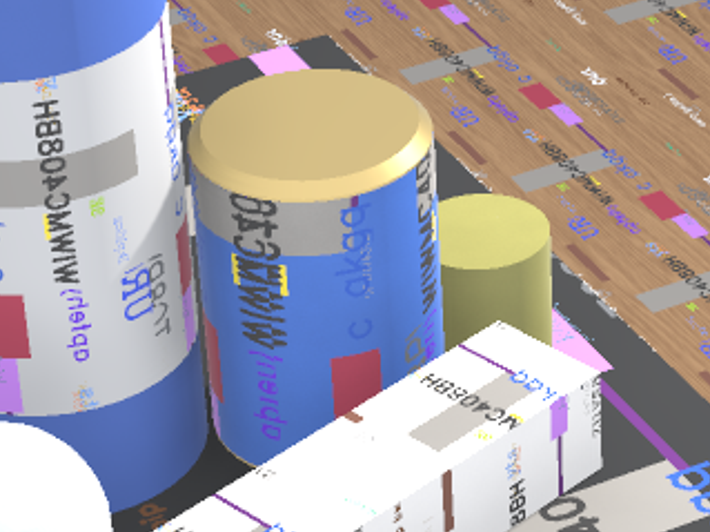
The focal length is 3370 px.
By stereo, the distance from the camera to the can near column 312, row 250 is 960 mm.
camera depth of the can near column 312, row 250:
960 mm.
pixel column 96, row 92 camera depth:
930 mm.
